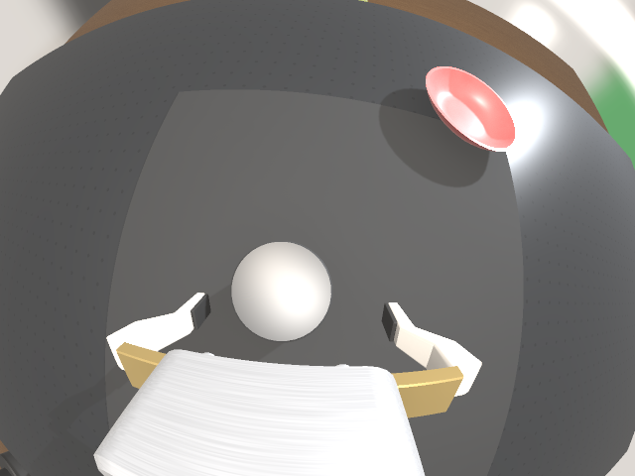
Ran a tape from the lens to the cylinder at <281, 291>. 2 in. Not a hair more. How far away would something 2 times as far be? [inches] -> 4 in
